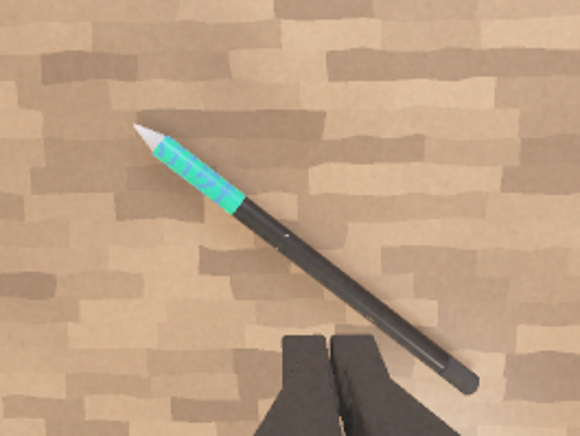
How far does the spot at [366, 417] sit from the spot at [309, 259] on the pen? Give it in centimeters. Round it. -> 10
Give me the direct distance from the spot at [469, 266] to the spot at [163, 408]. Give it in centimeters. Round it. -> 12
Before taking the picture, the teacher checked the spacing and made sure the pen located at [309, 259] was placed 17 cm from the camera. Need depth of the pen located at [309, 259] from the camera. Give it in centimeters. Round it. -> 17
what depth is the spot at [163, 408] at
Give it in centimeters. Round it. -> 19
